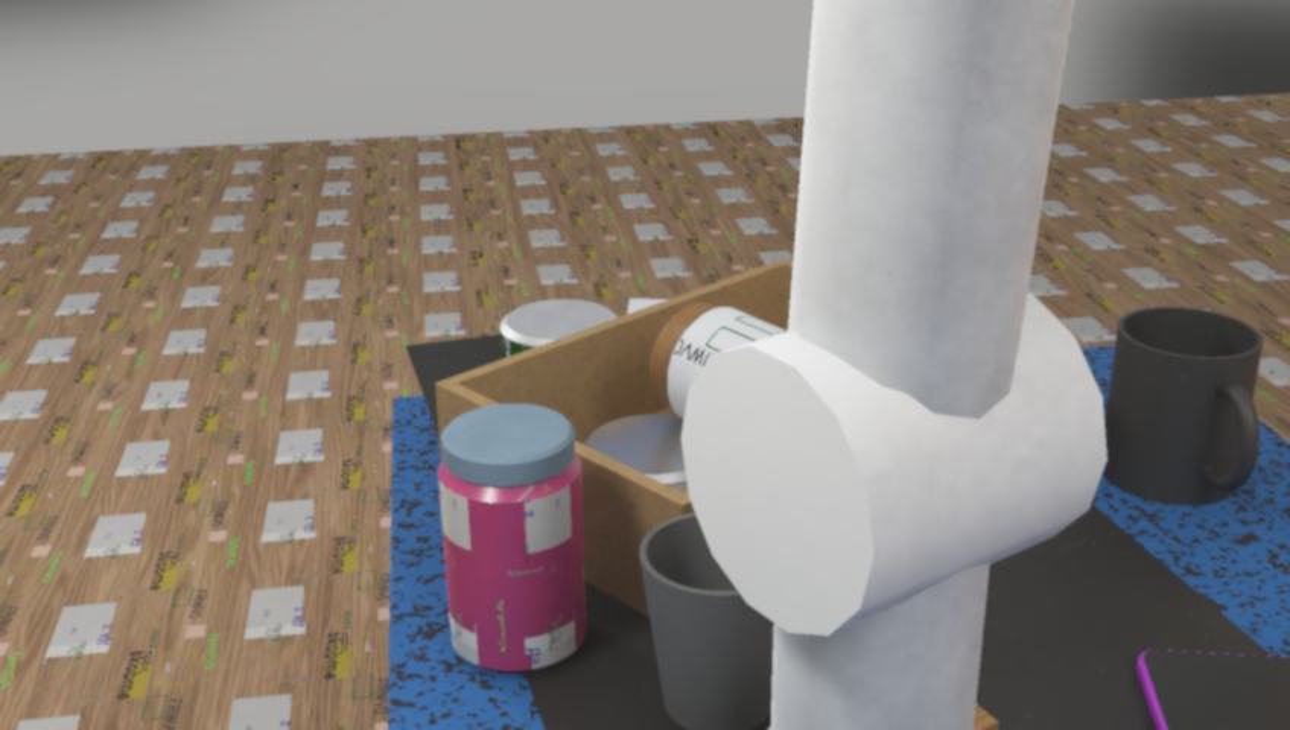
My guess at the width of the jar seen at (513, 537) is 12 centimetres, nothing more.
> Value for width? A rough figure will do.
around 6 centimetres
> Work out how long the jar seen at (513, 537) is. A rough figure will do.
around 13 centimetres
